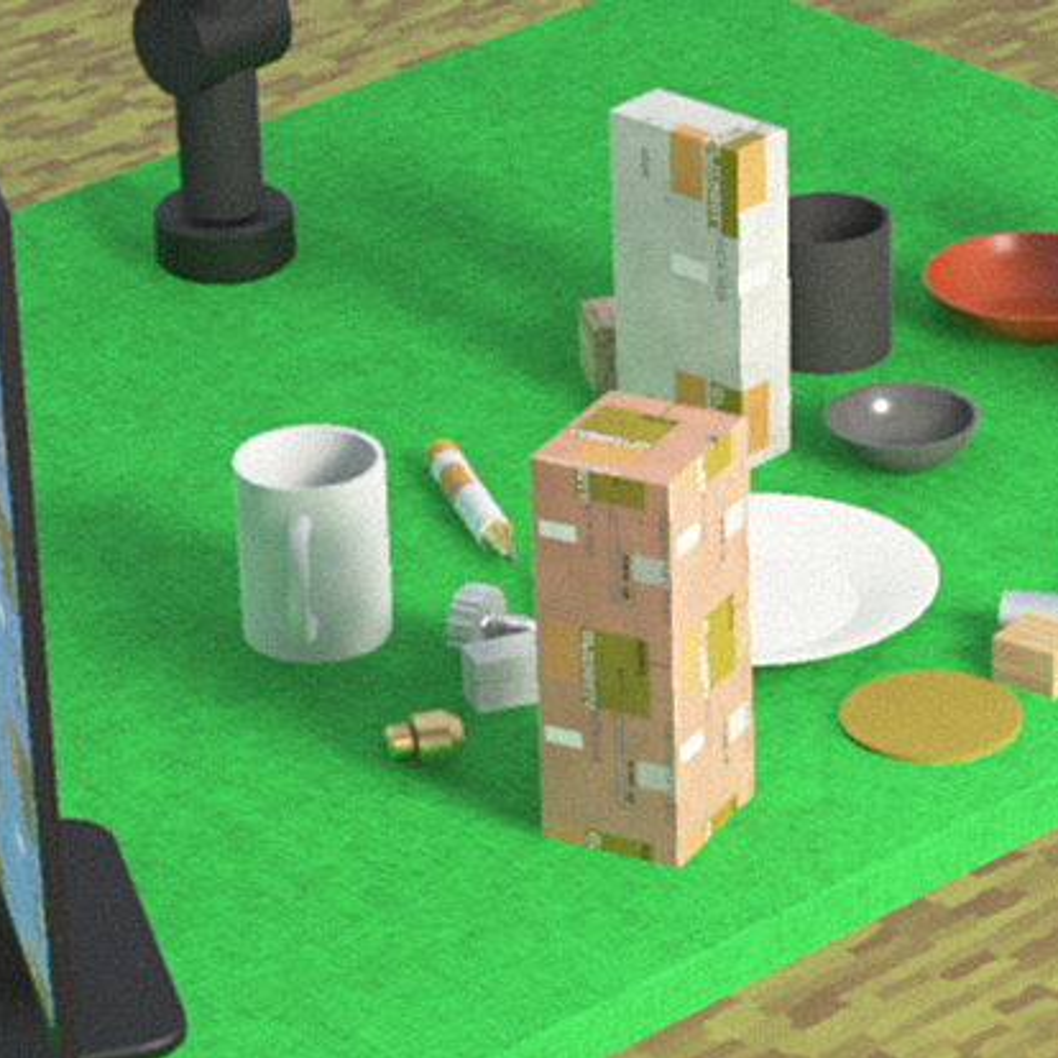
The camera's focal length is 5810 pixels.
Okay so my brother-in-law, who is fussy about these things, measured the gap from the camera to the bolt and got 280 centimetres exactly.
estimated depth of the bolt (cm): 280
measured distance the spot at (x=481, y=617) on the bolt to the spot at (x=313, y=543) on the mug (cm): 9
